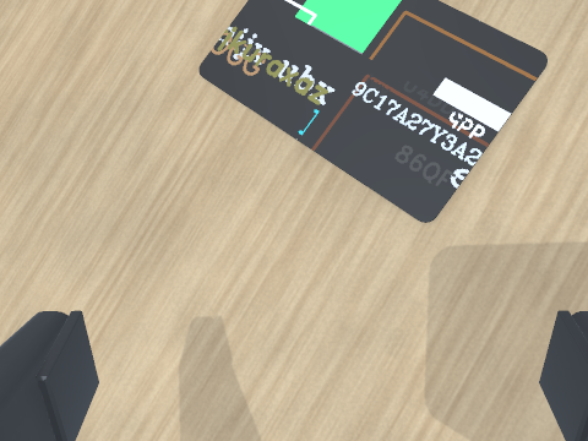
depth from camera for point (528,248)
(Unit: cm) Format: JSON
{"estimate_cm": 14.3}
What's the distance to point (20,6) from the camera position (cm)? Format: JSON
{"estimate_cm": 21.1}
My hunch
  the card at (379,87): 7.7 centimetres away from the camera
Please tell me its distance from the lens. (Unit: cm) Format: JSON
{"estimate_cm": 16.3}
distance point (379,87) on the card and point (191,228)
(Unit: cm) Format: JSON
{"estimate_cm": 6.6}
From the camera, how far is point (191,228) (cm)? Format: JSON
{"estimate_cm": 17.1}
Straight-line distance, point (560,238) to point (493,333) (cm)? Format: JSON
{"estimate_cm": 2.8}
